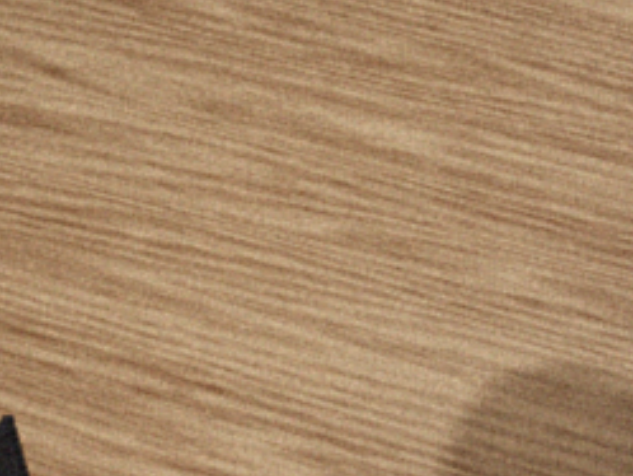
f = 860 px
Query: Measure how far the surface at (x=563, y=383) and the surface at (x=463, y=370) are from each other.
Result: 35mm
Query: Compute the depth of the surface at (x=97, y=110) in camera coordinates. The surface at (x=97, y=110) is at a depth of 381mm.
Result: 381mm
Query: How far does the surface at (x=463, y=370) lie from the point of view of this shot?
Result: 303mm
